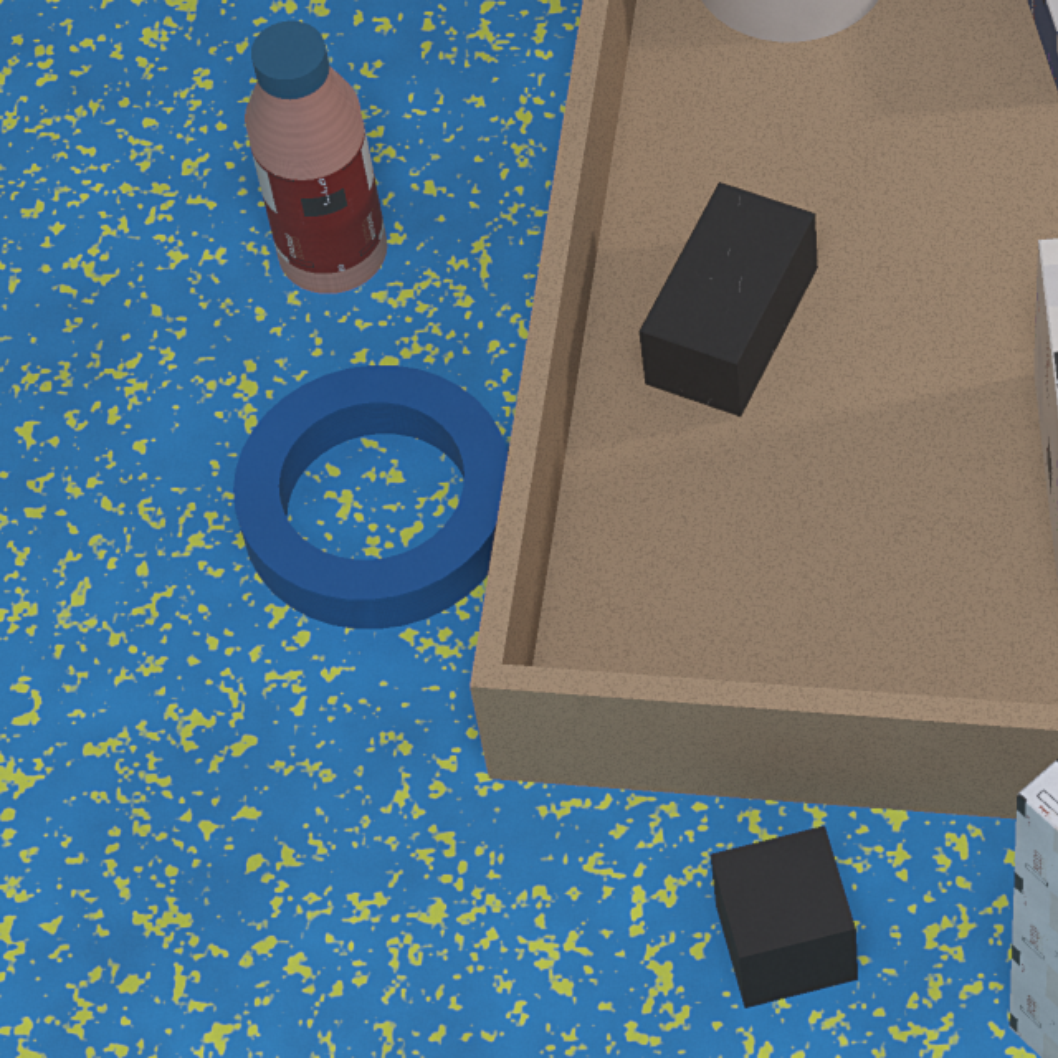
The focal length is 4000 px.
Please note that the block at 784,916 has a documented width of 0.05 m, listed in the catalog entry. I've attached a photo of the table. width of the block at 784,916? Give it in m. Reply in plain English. Measured across, the block at 784,916 comes to 0.05 m.
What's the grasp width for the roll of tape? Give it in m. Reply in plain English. The width across the roll of tape works out to 0.12 m.
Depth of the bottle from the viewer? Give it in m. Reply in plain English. The scene depth at the bottle is 1.71 m.
